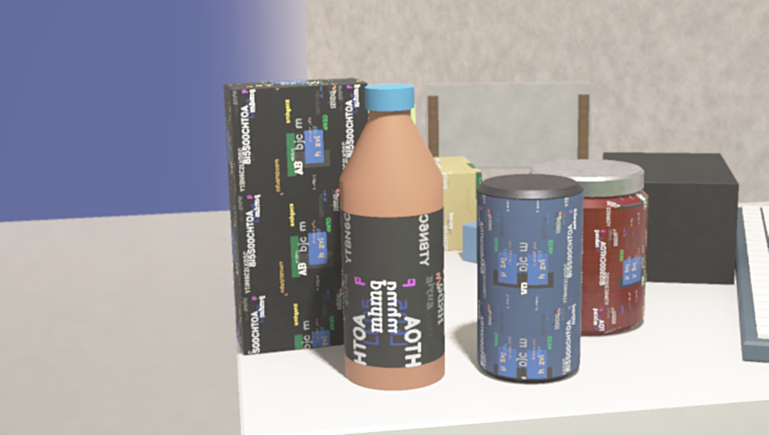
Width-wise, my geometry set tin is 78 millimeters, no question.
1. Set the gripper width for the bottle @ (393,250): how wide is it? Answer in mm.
Maybe 63 millimeters.
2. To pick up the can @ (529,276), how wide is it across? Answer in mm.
I'd put it at 64 millimeters.
